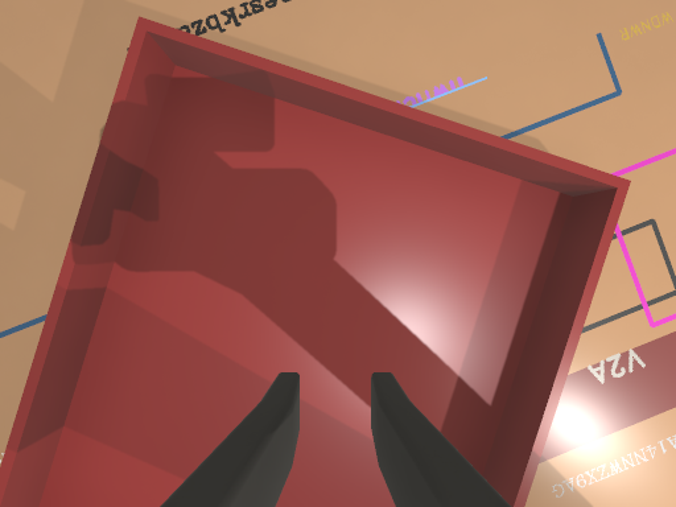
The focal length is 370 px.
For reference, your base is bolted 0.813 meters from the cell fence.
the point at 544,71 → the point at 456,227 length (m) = 0.119
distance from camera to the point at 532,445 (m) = 0.208
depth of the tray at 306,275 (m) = 0.238
